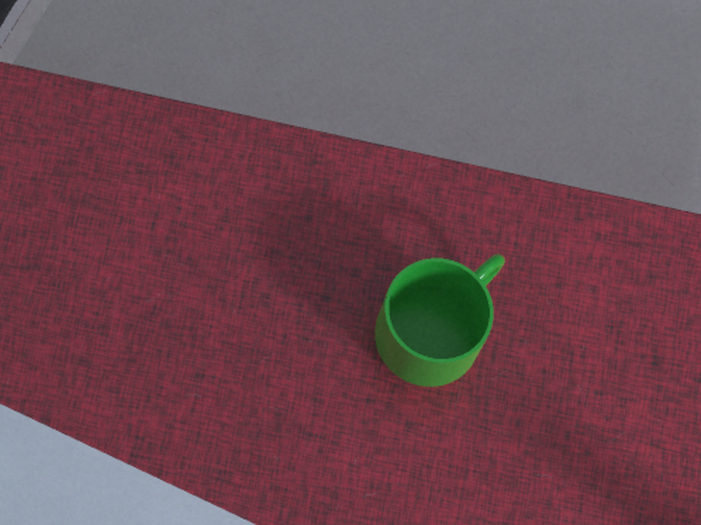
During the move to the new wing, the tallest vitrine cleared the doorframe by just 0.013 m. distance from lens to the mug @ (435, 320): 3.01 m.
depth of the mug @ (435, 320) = 3.01 m
